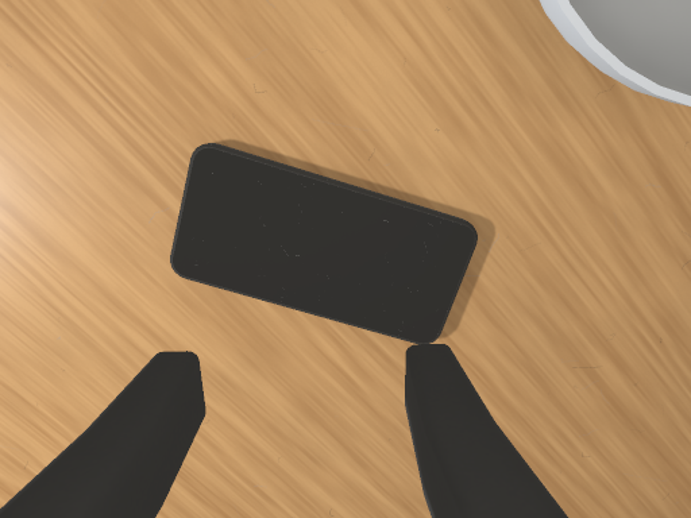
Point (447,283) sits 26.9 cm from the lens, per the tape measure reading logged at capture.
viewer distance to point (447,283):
26.9 cm
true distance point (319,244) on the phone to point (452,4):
13.8 cm
